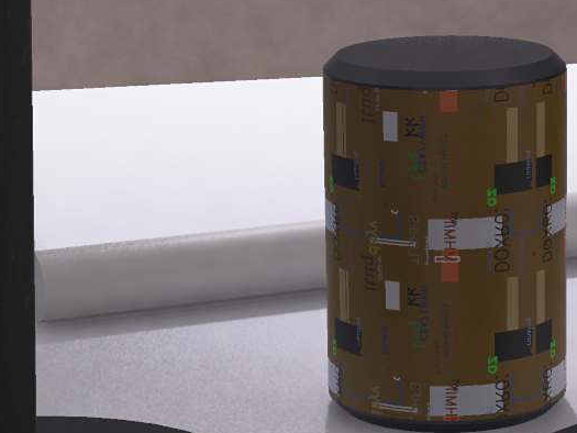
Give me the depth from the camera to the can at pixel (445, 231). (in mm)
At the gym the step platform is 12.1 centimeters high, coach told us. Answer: 775mm or so.
